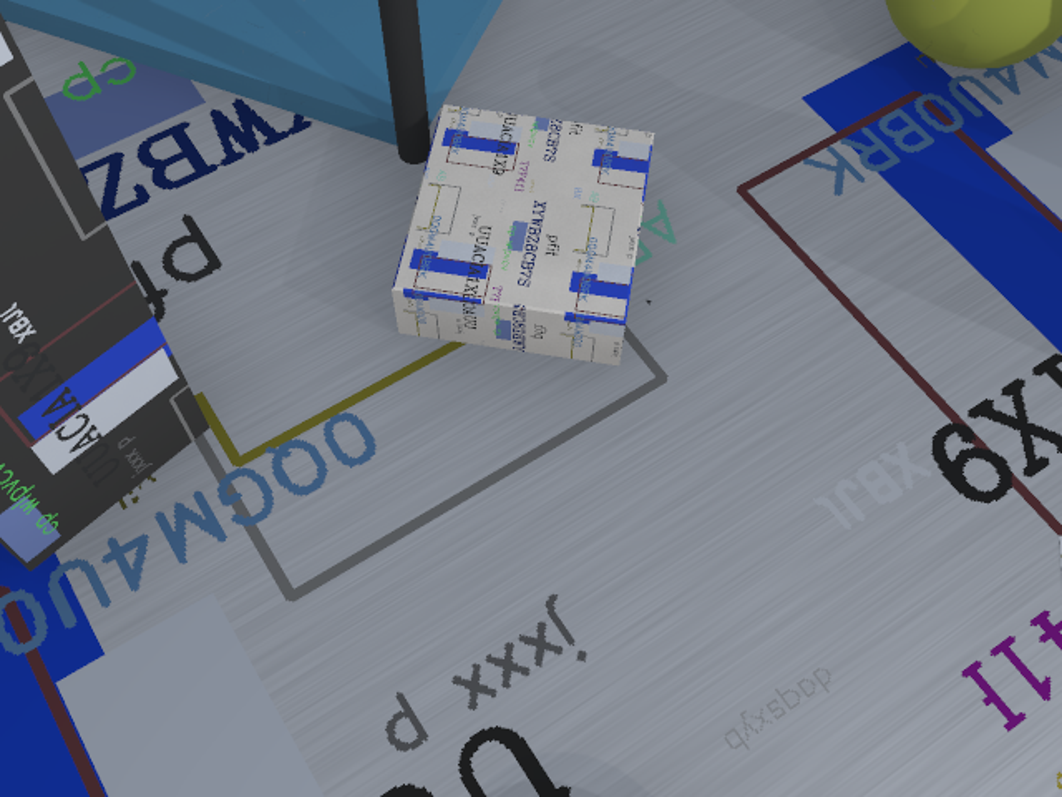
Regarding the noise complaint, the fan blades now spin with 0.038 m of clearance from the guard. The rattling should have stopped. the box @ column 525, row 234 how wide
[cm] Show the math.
Depth ≈ 38.6 cm
Endpoints: (411, 215), (636, 249)
Span in pixels = √((636 - 411)² + (249 - 215)²) = 228 px
Focal length ≈ 1150 px
Physical span = depth × span in pixels / focal length = 38.6 × 228 / 1150 = 7.7 cm
